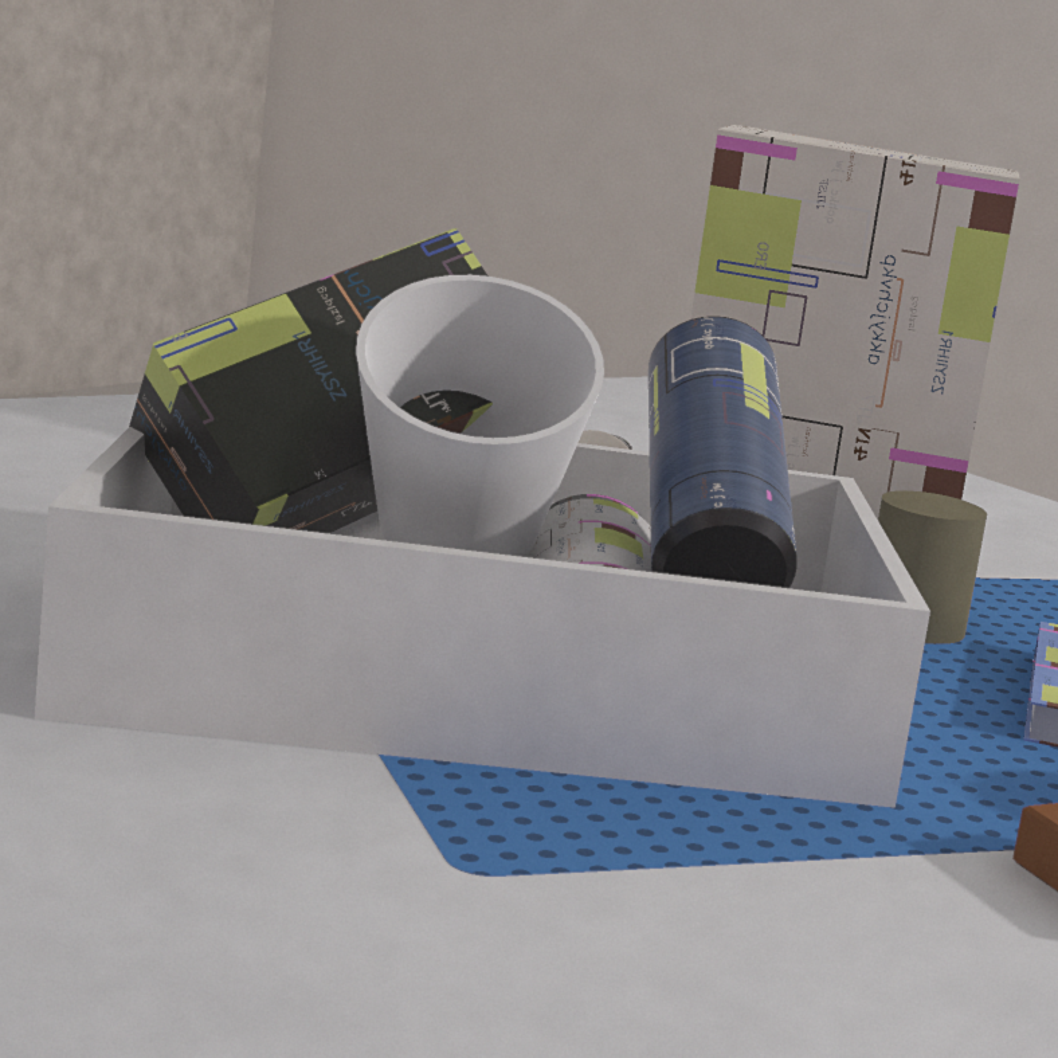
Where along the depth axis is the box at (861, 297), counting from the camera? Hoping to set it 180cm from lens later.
96cm.
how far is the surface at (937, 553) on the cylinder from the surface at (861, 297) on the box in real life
14cm.
